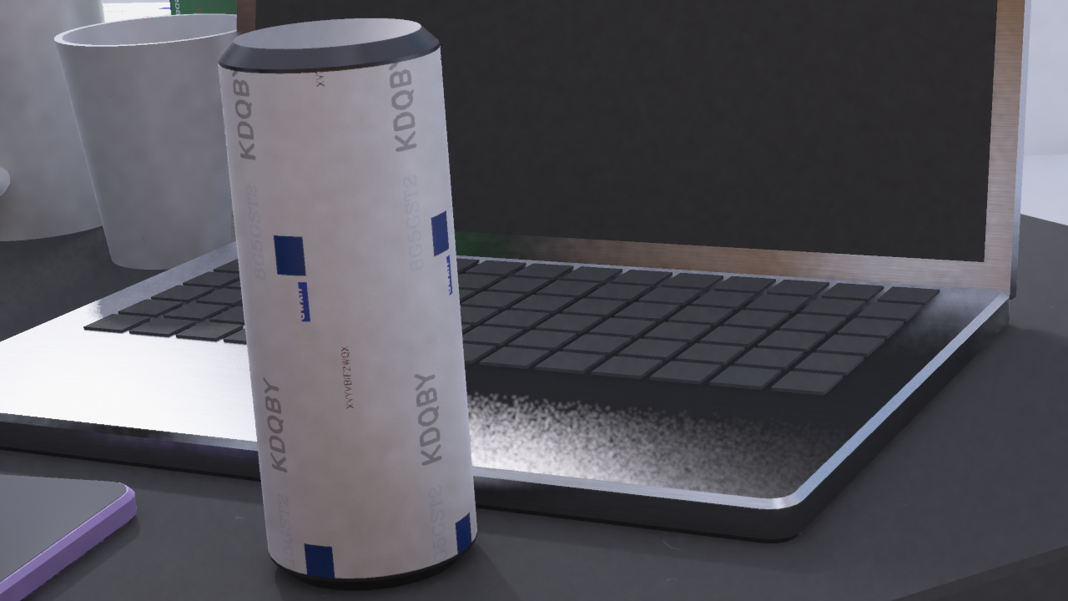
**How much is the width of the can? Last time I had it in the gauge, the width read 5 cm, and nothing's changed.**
5 cm

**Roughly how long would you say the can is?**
13 cm

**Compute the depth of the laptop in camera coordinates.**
75 cm

